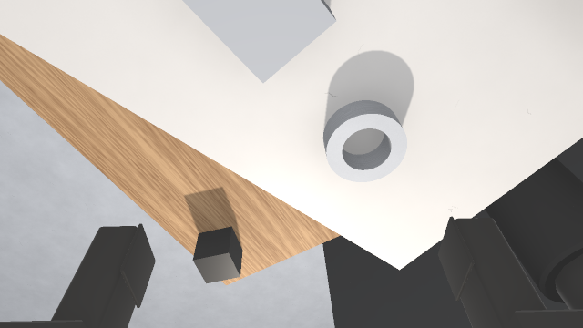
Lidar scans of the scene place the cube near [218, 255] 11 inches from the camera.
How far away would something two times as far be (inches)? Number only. 22
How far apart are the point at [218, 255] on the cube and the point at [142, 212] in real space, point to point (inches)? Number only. 34.3
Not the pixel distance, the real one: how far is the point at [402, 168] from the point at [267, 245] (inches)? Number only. 4.9
